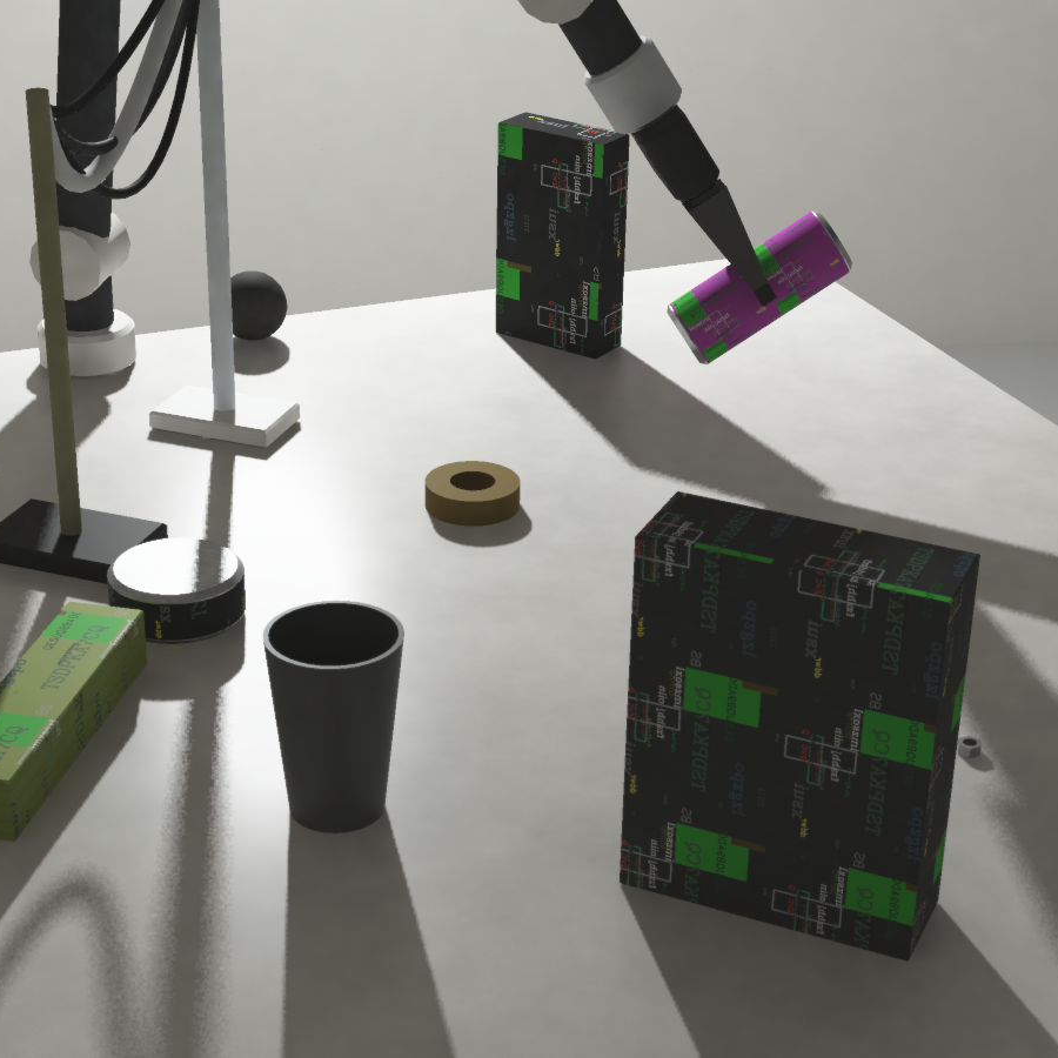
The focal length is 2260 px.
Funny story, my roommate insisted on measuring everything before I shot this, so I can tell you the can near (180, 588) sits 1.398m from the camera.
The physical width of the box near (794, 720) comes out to 0.165m.
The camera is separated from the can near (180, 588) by 1.398m.
